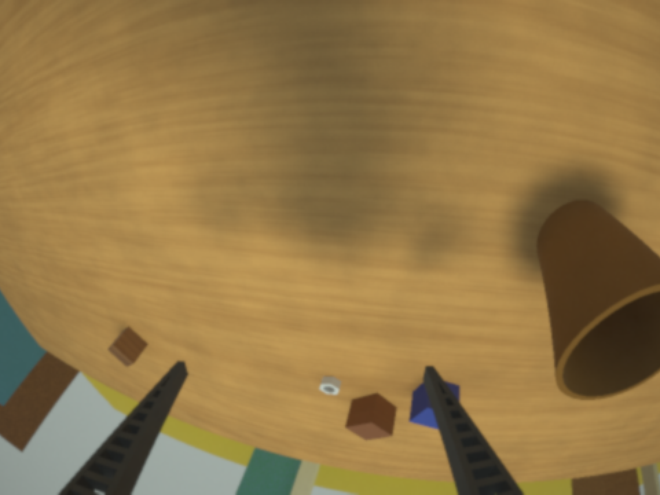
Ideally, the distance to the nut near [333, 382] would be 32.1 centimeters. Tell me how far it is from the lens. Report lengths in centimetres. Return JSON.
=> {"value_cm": 25.9}
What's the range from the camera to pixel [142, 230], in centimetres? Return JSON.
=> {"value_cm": 22}
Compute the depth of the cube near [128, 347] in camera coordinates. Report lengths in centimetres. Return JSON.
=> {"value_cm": 30.7}
